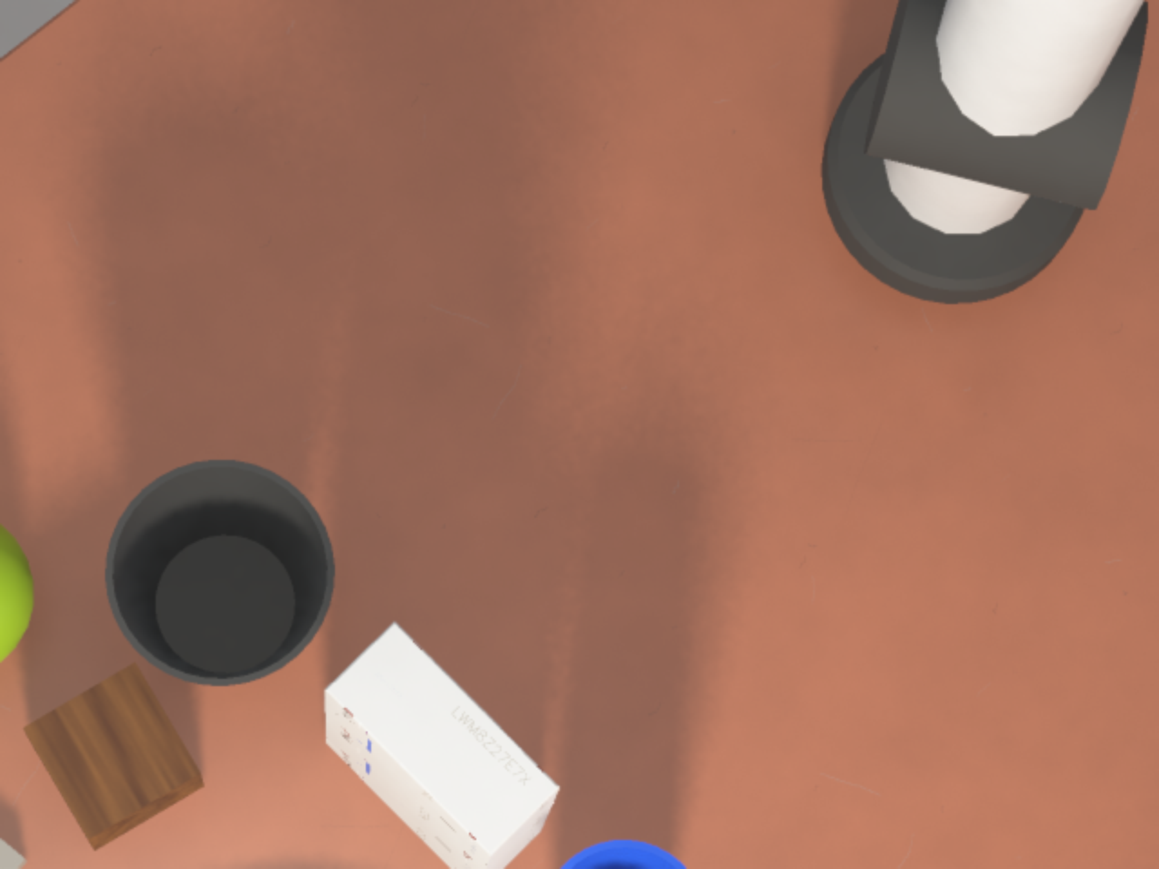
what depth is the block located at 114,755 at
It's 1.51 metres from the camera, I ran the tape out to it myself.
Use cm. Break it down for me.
Distance from the camera ≈ 151.0 cm (from the question)
Answer: 151.0 cm
